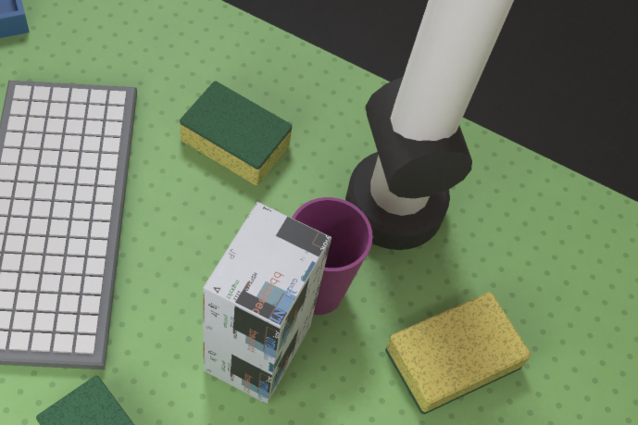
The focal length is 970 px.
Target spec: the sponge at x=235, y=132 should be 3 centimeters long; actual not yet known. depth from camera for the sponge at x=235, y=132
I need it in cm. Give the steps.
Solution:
Physical span ≈ 9.9 cm
Opposite edges: (192, 106), (279, 158)
Span in pixels = √((279 - 192)² + (158 - 106)²) = 101 px
Distance from the camera = focal length · physical span / span in pixels = 970 · 9.9 / 101 = 95.1 cm
